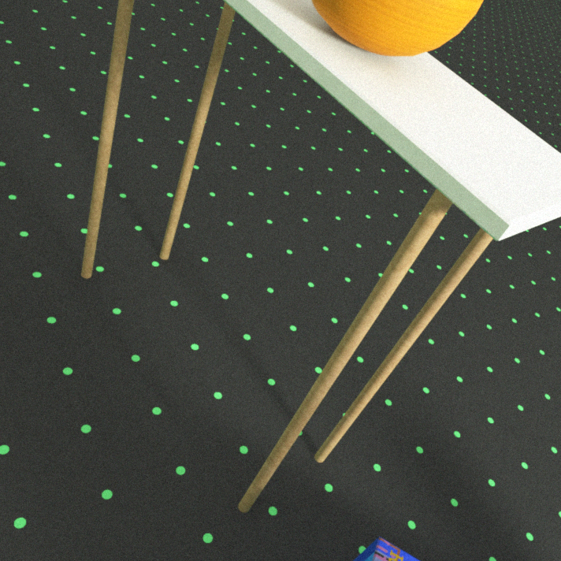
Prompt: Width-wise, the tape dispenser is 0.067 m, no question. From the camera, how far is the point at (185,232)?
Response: around 0.497 m

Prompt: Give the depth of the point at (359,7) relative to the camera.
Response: around 0.191 m

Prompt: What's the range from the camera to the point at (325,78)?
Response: around 0.198 m

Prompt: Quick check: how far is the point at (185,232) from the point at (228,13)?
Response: around 0.206 m

